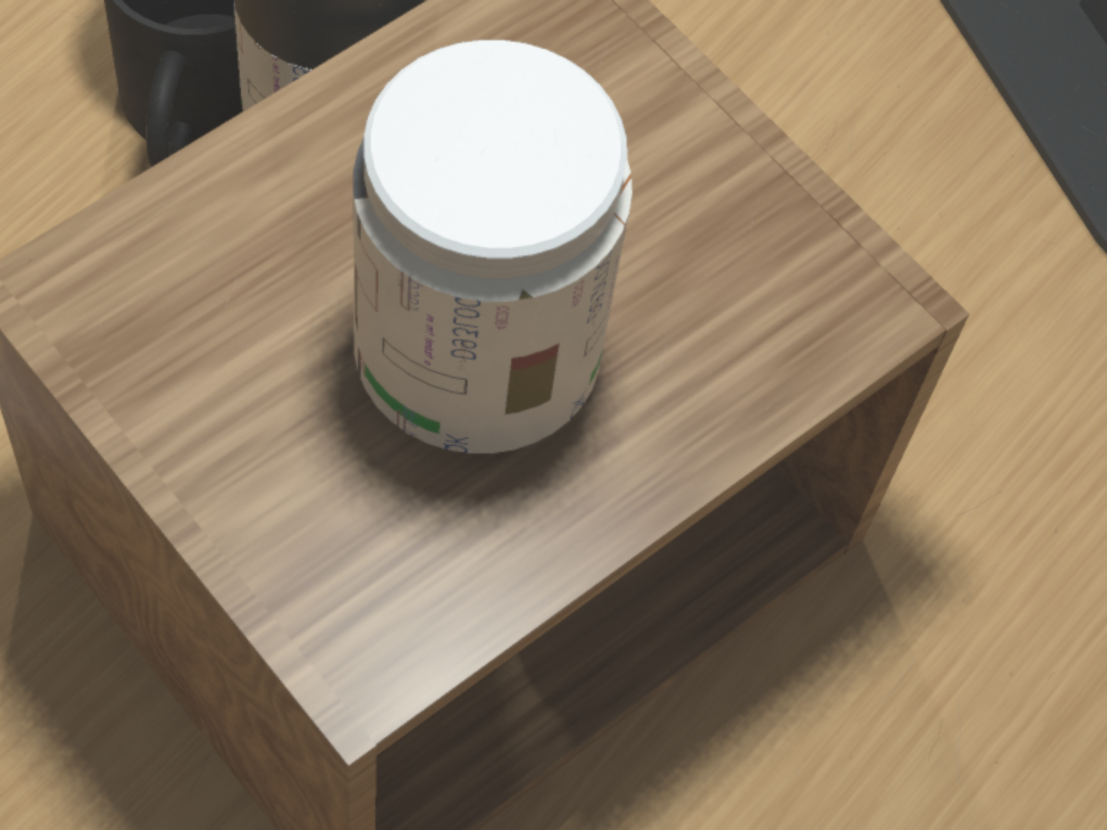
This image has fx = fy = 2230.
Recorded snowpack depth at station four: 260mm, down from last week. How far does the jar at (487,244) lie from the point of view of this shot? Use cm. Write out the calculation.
Real size ≈ 7.8 cm
Opposite edges: (354, 246), (621, 246)
Apparent size = 621 − 354 = 267 px
Depth = focal length × real size ÷ apparent size = 2230 × 7.8 ÷ 267 = 65.1 cm
